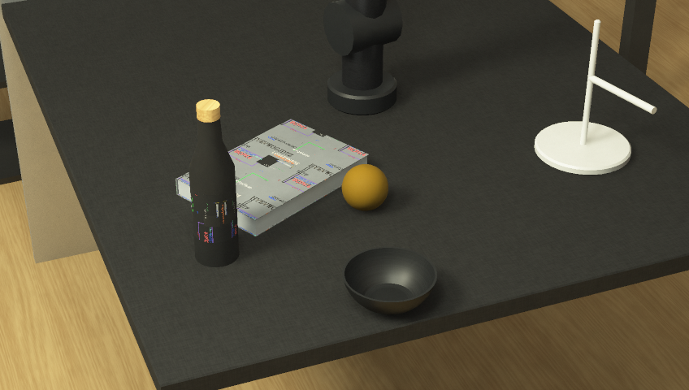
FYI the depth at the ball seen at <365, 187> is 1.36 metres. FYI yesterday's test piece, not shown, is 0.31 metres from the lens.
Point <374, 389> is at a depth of 1.83 metres.
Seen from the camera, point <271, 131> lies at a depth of 1.5 metres.
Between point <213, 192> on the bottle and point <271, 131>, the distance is 0.26 metres.
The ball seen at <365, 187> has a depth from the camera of 1.36 metres.
